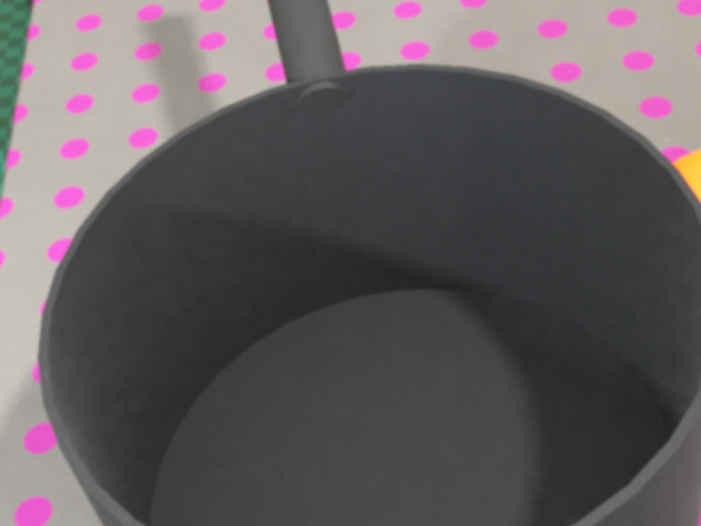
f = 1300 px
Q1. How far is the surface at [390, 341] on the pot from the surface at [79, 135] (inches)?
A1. about 8.2 in

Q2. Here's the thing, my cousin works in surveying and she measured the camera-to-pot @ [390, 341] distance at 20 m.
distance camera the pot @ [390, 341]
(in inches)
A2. Roughly 20 in. The 20 m figure must have the wrong number or unit.

